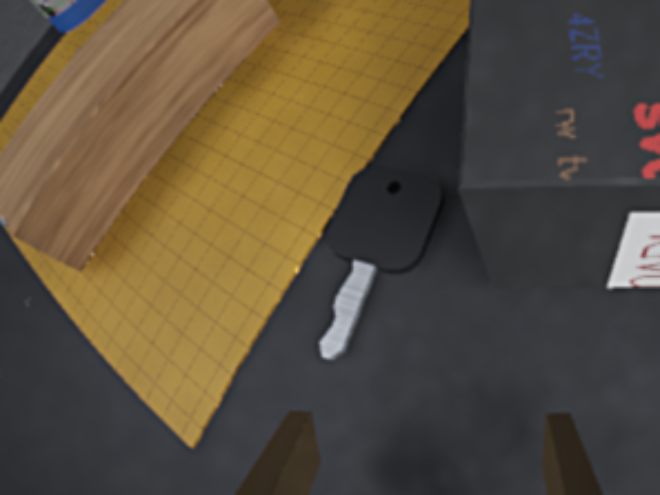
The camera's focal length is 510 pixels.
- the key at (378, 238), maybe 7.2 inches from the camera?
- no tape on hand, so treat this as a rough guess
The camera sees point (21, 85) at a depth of 11.2 inches.
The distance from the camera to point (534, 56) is 3.1 inches.
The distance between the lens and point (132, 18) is 6.8 inches.
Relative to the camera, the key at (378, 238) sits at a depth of 5.2 inches.
